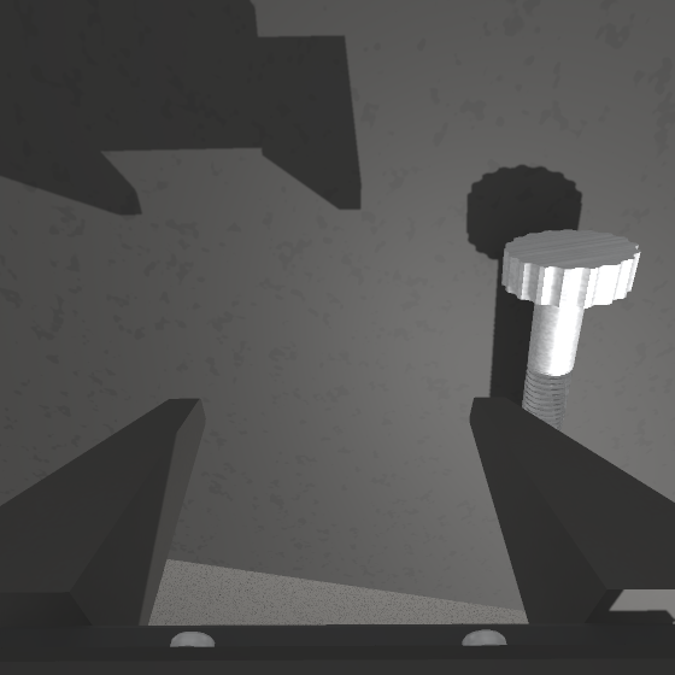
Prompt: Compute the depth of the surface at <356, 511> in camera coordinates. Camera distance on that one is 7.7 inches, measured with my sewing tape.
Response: 7.7 inches

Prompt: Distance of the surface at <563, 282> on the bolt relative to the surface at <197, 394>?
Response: 5.2 inches

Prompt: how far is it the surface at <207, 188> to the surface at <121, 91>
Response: 1.2 inches

